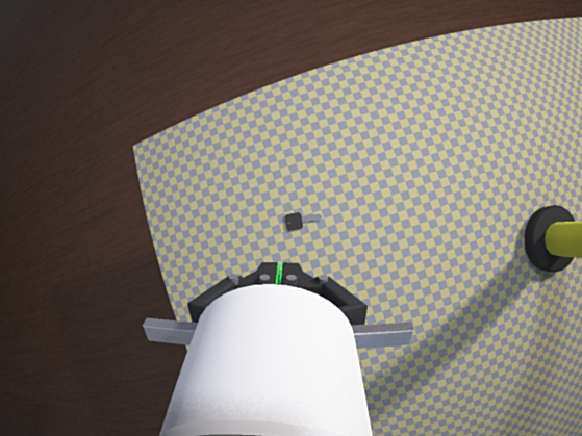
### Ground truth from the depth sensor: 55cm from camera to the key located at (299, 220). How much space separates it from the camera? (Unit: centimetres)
55

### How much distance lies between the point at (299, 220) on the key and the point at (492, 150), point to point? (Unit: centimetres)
38

